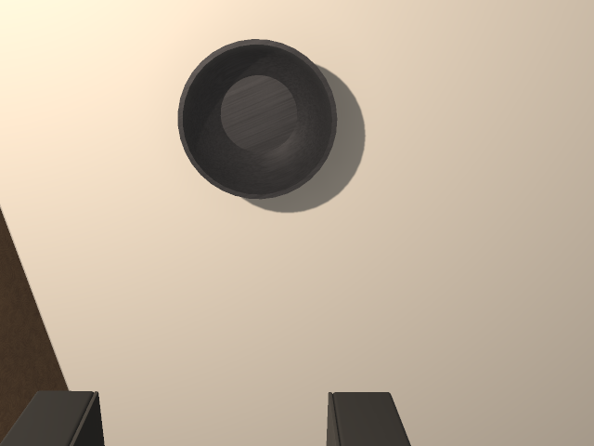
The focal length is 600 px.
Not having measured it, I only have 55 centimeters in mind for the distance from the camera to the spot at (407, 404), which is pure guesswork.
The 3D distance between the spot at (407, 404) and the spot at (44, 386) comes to 80.3 centimeters.
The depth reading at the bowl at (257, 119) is 39.5 centimeters.
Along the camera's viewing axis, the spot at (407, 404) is 47.3 centimeters out.
